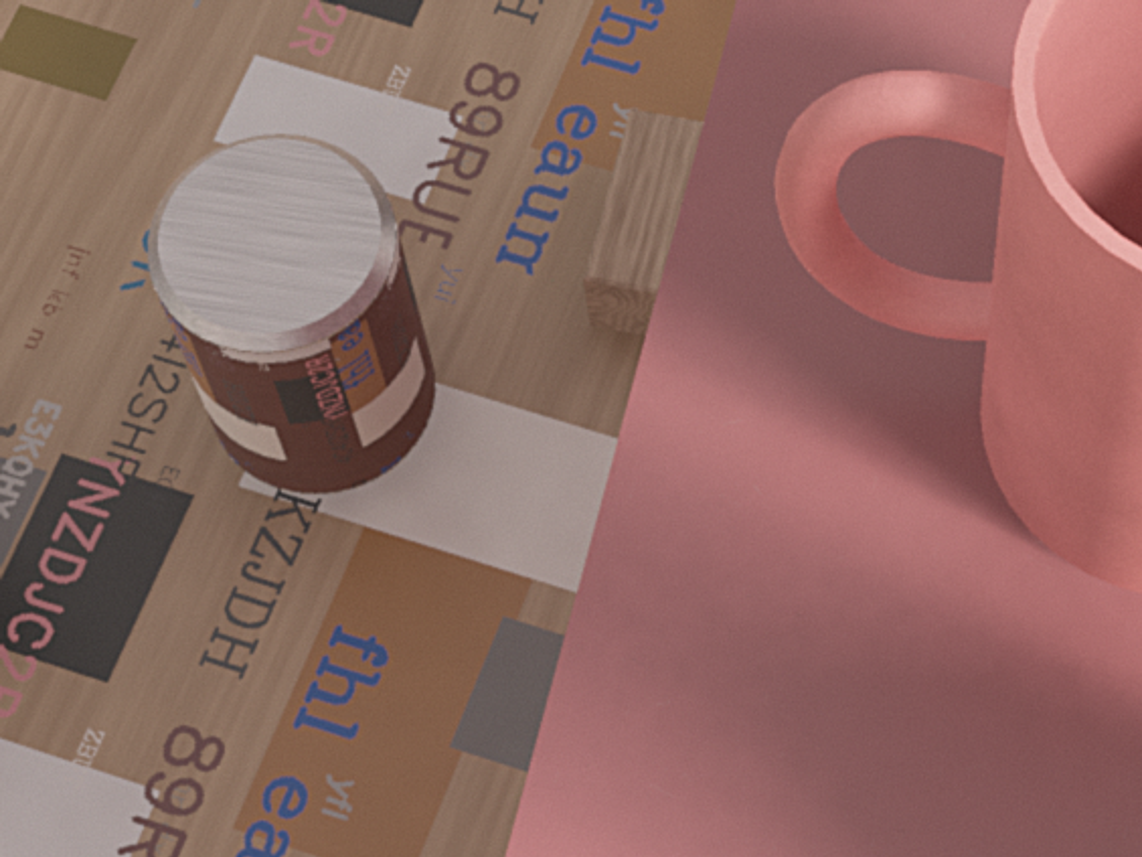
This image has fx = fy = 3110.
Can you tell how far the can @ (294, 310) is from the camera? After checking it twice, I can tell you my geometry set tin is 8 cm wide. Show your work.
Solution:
Real span: about 7.1 cm
Edges: (185, 358), (407, 269)
Span in the image = sqrt((407 - 185)^2 + (358 - 269)^2) = 239 px
Depth = focal length * real span / span in the image = 3110 * 7.1 / 239 = 92.4 cm
